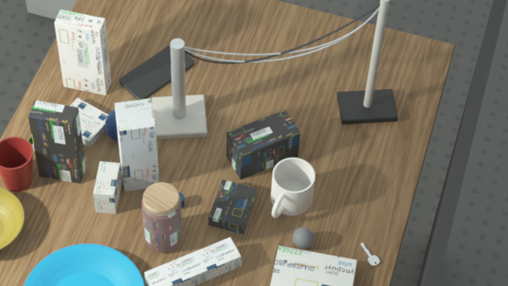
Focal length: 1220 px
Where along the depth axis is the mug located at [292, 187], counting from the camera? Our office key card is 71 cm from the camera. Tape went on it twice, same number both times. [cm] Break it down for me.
Actual size ≈ 11.0 cm
Opposite edges: (290, 215), (294, 157)
Size in the image = √((294 - 290)² + (215 - 157)²) = 58 px
Depth = focal length × actual size / size in the image = 1220 × 11.0 / 58 = 231.4 cm
